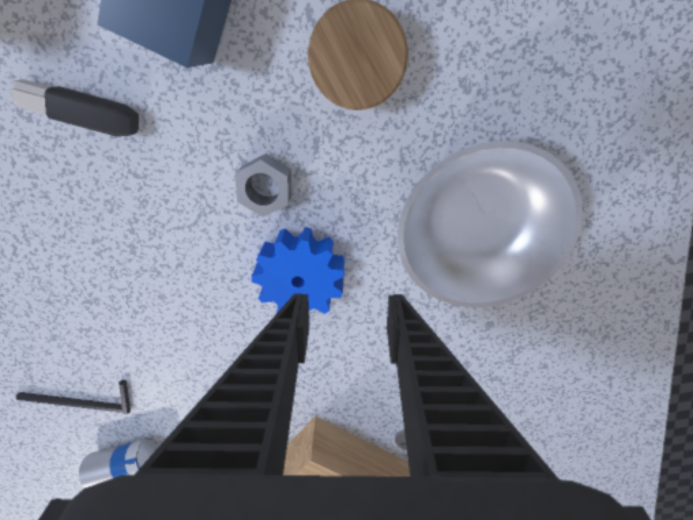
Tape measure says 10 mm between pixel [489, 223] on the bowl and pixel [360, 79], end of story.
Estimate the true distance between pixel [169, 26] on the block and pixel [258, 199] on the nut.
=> Approximately 8.4 centimeters
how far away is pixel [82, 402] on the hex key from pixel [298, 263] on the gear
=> Approximately 20.3 centimeters
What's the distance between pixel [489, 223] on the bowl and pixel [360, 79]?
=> About 10.3 centimeters, going by the photo. Is 10 mm a typo?
